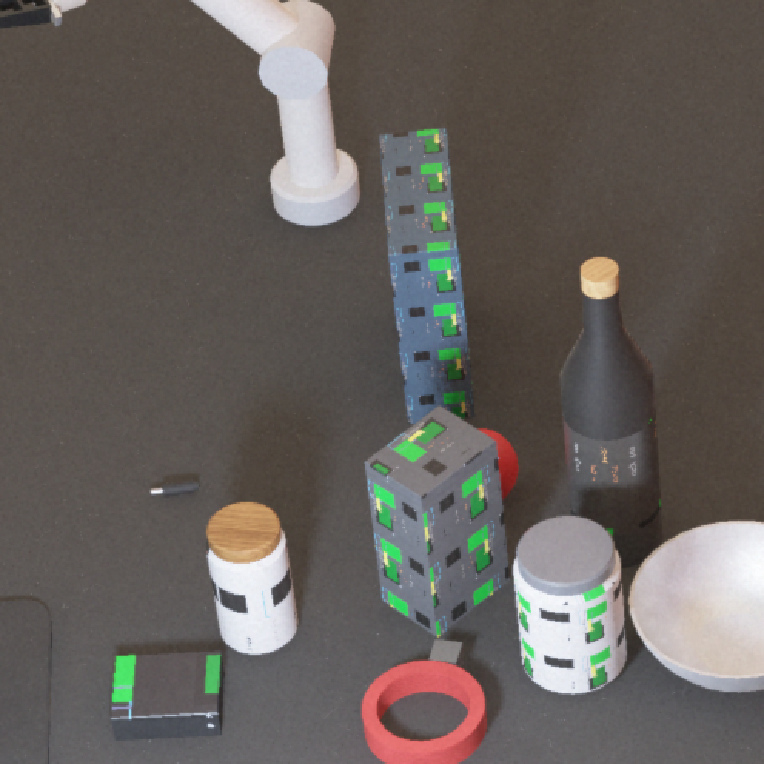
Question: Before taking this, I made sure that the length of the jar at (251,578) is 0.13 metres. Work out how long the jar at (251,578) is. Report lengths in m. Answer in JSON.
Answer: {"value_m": 0.13}

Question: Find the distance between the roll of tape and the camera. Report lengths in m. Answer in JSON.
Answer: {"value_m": 3.16}

